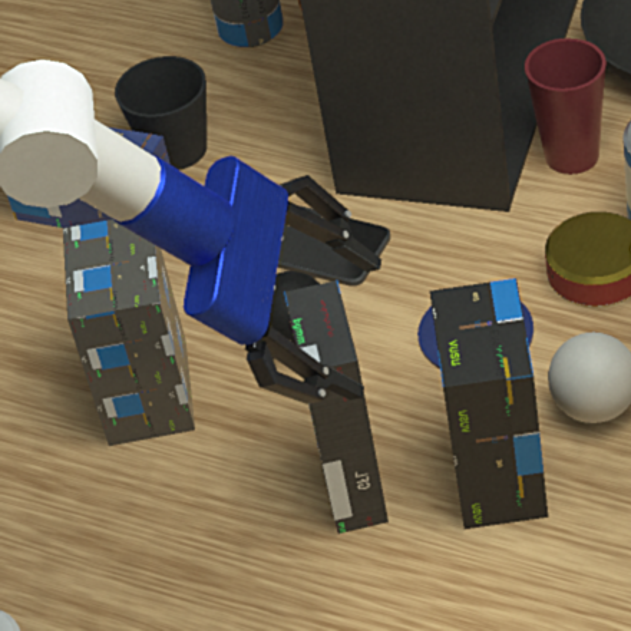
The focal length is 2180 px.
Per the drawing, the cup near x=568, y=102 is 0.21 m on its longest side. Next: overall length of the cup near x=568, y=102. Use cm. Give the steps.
Actual span ~ 21.0 cm (given)
Answer: 21.0 cm
